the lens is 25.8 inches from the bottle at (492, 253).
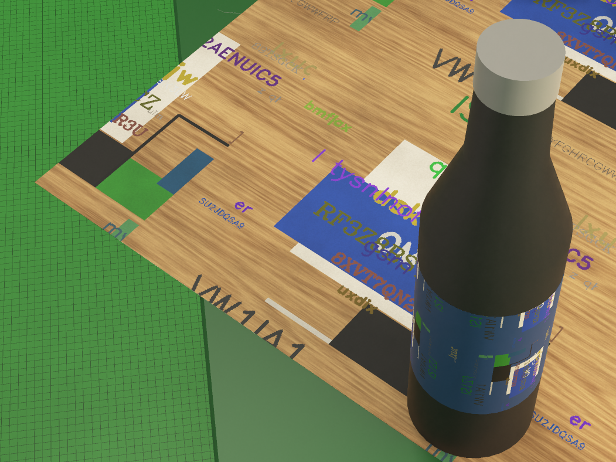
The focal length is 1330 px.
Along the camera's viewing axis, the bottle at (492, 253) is 25.8 inches out.
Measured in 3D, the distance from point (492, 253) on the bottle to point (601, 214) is 11.5 inches.
